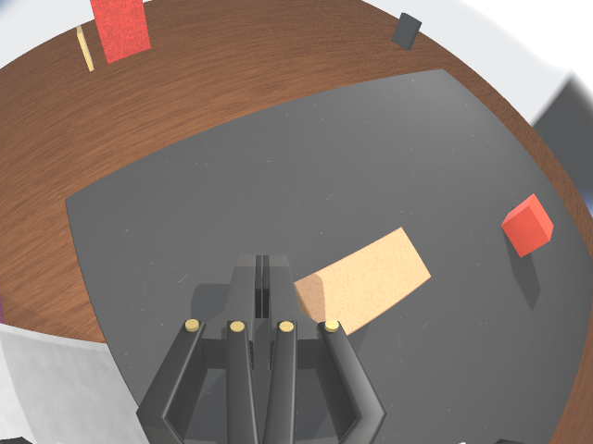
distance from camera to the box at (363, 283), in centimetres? 14.6 centimeters or so.
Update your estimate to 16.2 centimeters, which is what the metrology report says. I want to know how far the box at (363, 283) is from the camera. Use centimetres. You said it's 16.2 centimeters.
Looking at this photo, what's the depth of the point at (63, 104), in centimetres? Depth: 141.4 centimeters.
